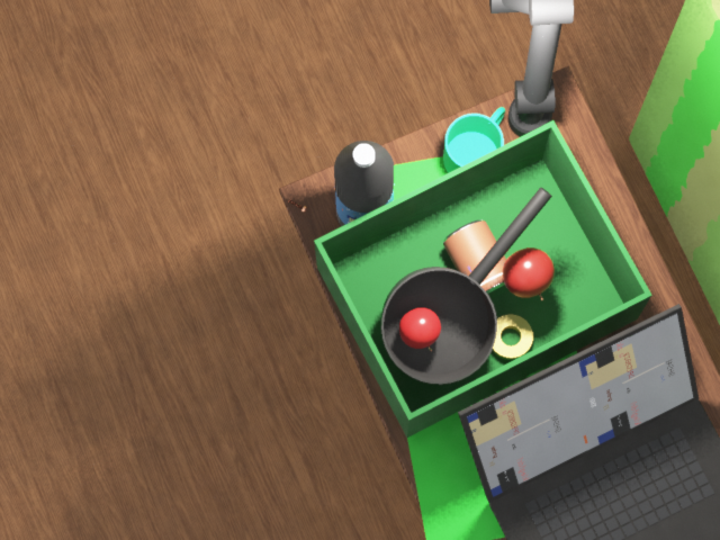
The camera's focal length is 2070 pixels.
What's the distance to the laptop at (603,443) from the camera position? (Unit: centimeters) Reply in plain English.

Relative to the camera, the laptop at (603,443) sits at a depth of 312 centimeters.

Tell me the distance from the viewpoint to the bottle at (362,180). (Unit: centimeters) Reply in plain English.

Seen from the camera, the bottle at (362,180) lies at a depth of 296 centimeters.

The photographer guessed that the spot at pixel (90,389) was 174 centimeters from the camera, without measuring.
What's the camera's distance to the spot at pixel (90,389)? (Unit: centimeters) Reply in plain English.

The spot at pixel (90,389) sits 387 centimeters from the camera.

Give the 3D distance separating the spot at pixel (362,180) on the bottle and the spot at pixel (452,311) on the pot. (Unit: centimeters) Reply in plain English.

The direct distance between the spot at pixel (362,180) on the bottle and the spot at pixel (452,311) on the pot works out to 28 centimeters.

